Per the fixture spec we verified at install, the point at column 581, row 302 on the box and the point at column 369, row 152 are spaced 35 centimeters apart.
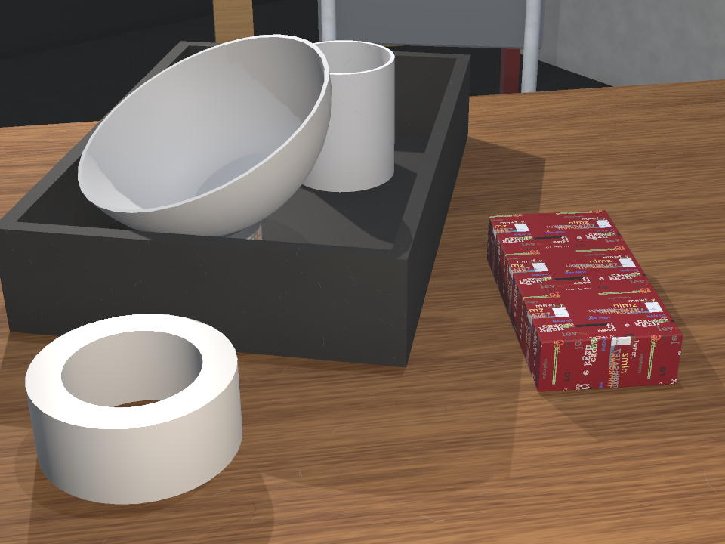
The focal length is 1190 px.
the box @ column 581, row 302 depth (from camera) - 94 centimeters
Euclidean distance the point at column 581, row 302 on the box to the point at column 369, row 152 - 35 centimeters
